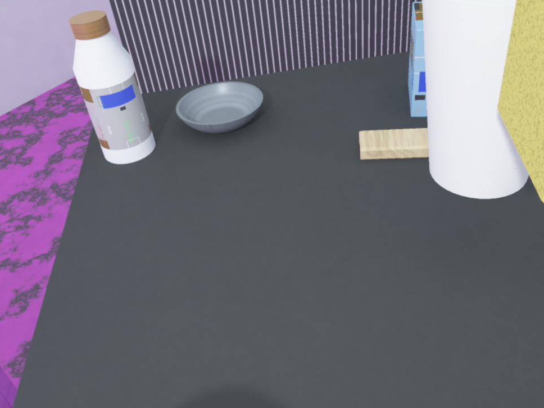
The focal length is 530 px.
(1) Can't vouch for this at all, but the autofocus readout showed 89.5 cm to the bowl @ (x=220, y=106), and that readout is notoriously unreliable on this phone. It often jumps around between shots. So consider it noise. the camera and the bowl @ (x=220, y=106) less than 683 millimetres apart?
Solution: yes
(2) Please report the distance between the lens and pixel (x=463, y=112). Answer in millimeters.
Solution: 272 millimetres
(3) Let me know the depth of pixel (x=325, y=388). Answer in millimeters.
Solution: 286 millimetres
